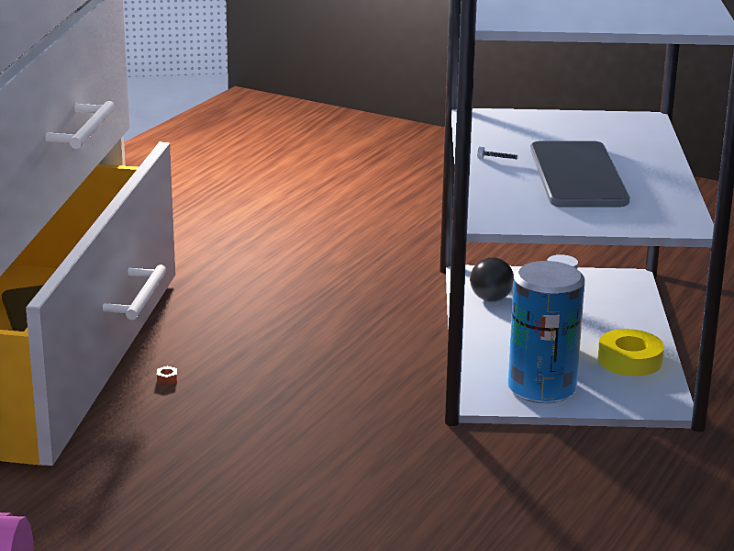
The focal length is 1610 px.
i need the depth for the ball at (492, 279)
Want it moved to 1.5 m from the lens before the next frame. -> about 1.69 m
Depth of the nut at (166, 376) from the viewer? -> about 1.56 m
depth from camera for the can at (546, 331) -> about 1.49 m
